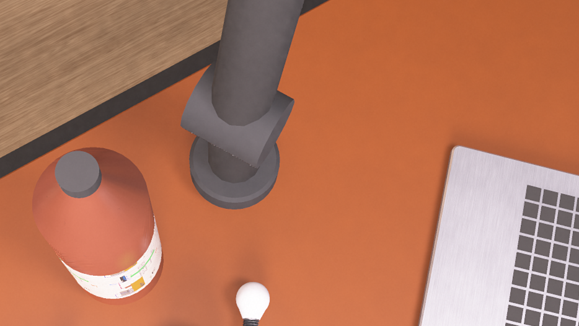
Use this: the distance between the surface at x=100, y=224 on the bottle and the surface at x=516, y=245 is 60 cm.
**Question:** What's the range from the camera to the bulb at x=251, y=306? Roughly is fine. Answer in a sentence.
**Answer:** The depth of the bulb at x=251, y=306 is 117 cm.

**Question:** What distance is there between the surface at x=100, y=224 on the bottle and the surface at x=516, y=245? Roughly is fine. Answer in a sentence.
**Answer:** Measured in 3D, the distance from the surface at x=100, y=224 on the bottle to the surface at x=516, y=245 is 60 cm.

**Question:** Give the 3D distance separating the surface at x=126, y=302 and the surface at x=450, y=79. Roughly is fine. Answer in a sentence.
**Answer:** The straight-line distance between the surface at x=126, y=302 and the surface at x=450, y=79 is 54 cm.

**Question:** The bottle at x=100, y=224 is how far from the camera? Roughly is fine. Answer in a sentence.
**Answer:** Relative to the camera, the bottle at x=100, y=224 sits at a depth of 89 cm.

